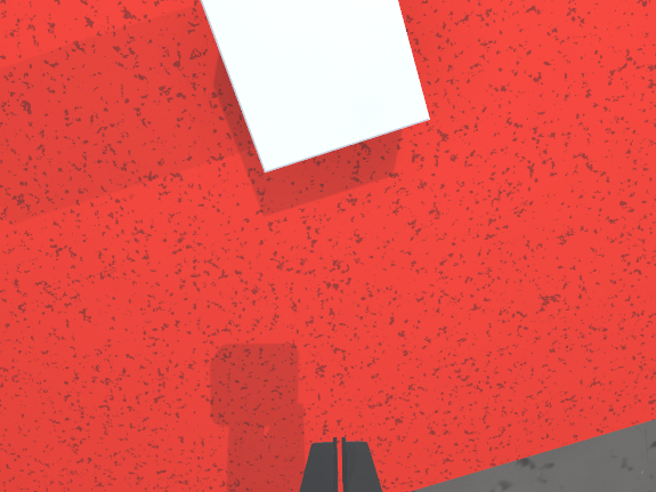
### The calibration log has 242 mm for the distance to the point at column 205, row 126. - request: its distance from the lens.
242 mm

